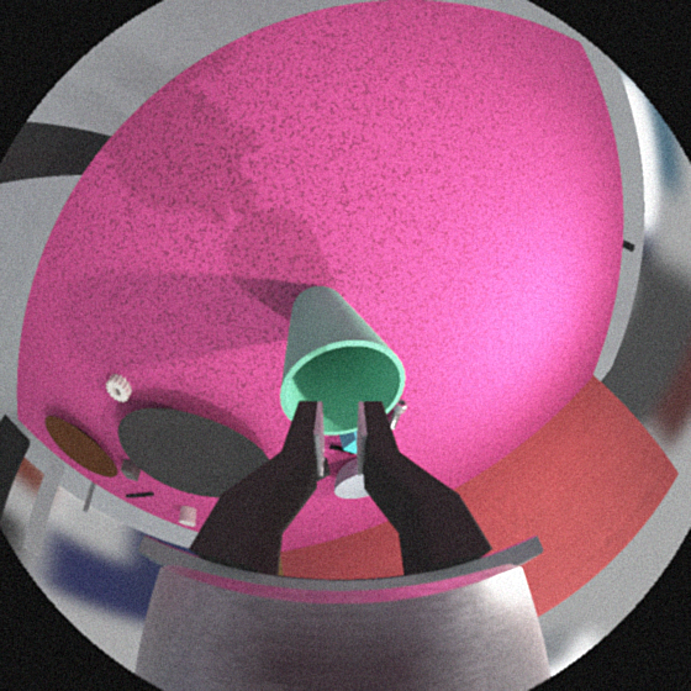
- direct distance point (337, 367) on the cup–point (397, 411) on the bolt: 14.6 cm.
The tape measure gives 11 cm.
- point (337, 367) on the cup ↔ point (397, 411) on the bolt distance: 11 cm.
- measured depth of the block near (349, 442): 22.7 cm.
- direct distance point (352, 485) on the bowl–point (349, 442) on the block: 11.2 cm.
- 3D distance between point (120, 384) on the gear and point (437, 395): 31.1 cm.
